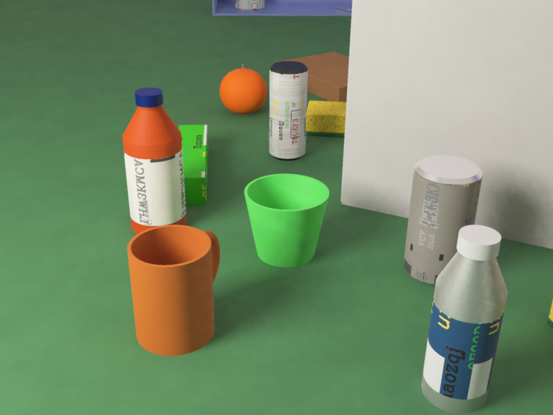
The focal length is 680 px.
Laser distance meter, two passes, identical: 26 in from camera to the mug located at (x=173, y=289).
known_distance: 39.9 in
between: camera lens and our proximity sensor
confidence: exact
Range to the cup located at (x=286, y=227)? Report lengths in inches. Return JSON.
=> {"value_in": 31.8}
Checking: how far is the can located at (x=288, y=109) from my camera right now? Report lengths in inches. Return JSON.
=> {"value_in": 43.1}
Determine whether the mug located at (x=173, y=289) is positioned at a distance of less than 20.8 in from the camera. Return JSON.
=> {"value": false}
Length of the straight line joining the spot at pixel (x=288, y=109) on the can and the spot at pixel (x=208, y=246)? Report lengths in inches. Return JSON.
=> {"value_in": 18.3}
